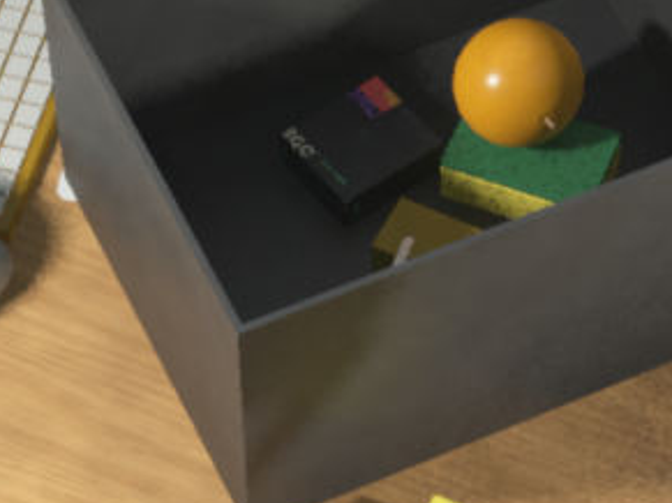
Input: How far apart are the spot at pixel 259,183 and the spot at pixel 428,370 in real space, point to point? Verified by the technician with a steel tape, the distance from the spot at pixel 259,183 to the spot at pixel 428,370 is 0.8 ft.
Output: 0.8 ft
